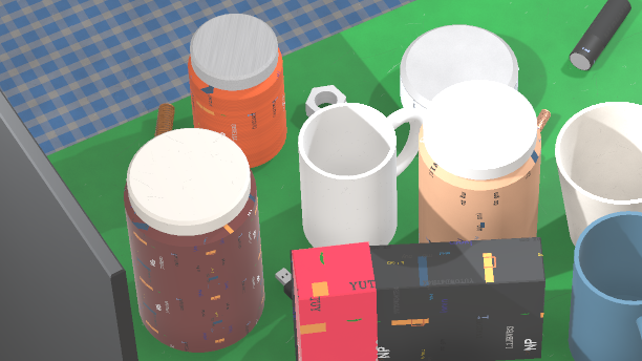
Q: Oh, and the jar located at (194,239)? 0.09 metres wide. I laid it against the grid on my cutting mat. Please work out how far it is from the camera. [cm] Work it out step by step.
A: True span ≈ 9.0 cm (given)
Opposite edges: (131, 245), (259, 234)
Span in pixels = √((259 - 131)² + (245 - 234)²) = 128 px
Focal length ≈ 2780 px
Distance = focal length · true span / span in pixels = 2780 · 9.0 / 128 = 195.5 cm
